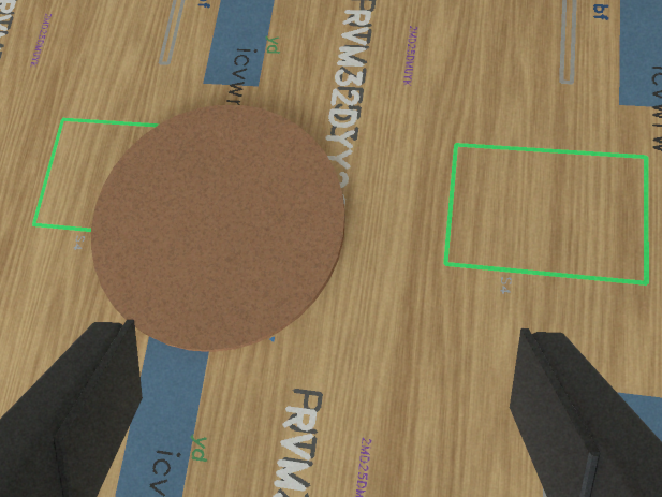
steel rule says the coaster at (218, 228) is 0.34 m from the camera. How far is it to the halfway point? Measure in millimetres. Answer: That comes to 170 millimeters.
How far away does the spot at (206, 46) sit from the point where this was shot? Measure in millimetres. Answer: Depth: 382 millimeters.
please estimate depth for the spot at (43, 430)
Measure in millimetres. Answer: The depth is 116 millimeters.
